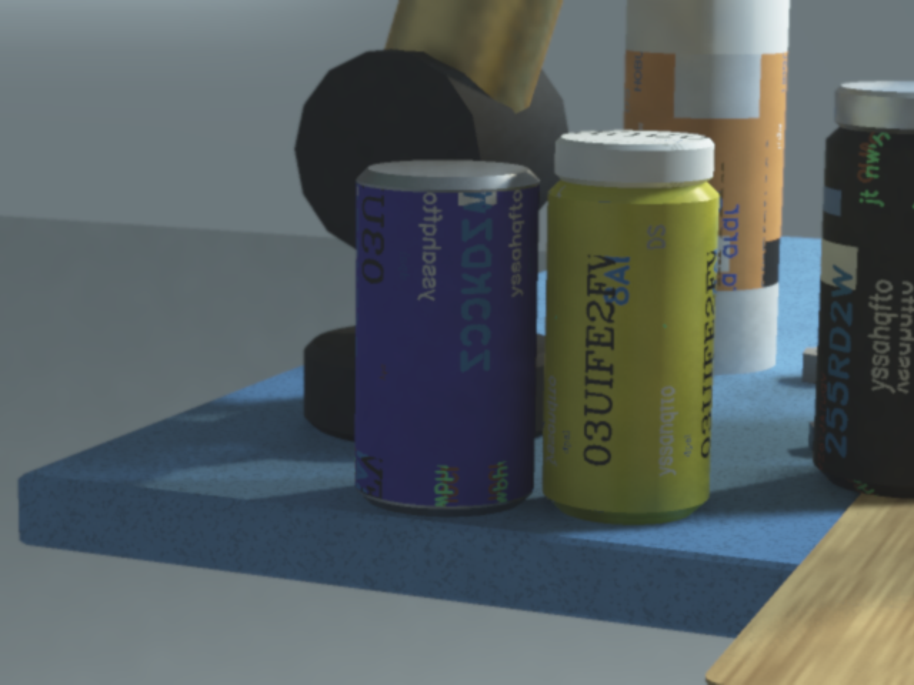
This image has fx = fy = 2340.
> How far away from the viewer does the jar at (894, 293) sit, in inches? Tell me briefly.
I'd estimate 33.2 inches.
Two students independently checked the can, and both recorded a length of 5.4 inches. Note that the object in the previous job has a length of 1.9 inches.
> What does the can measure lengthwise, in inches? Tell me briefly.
It's 5.4 inches.
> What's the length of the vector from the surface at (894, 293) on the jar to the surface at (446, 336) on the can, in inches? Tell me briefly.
It comes to 6.9 inches.
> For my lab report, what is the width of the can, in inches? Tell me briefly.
2.7 inches wide.
